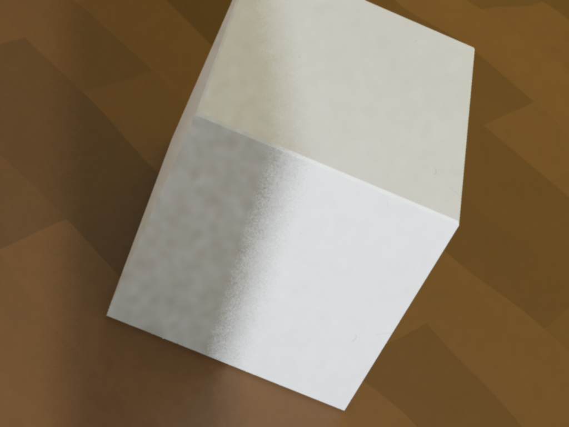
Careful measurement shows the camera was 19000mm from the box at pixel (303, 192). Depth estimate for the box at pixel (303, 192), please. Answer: That 19000mm doesn't fit this picture. I'd estimate 445mm.
